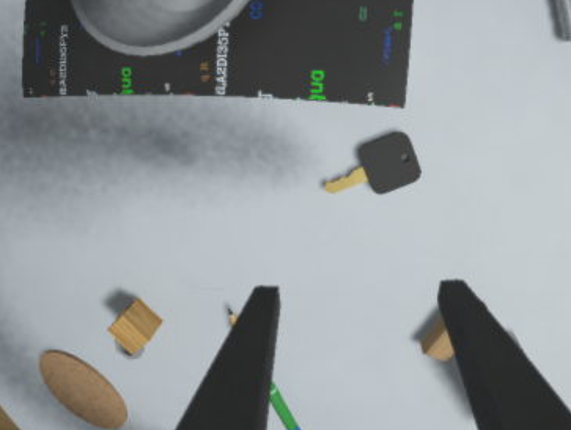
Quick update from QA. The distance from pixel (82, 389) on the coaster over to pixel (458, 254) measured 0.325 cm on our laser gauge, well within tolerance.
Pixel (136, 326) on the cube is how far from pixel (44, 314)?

That's roughly 0.116 m.

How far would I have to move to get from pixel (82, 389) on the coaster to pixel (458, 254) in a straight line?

About 0.325 m, going by the photo. Is 0.325 cm a typo?

